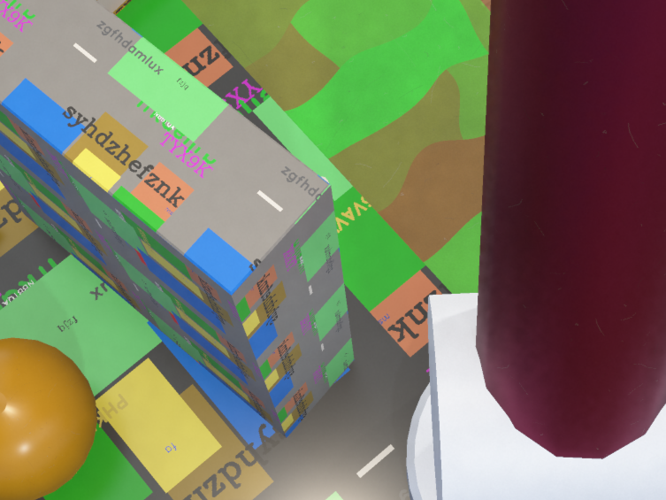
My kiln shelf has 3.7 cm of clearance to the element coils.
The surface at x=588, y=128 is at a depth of 43 cm.
